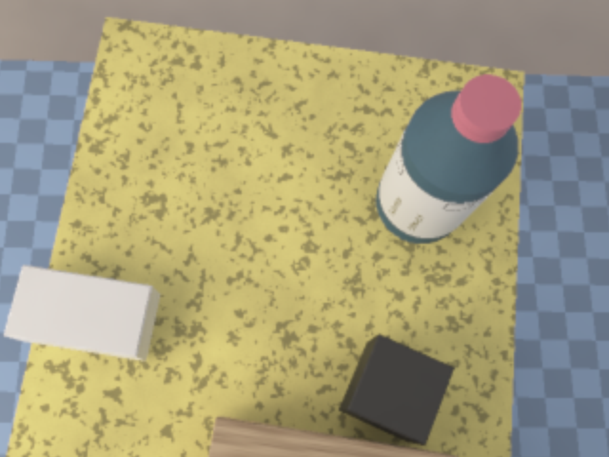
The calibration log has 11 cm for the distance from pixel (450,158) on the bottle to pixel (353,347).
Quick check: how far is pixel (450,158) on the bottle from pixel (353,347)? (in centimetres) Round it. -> 11 cm
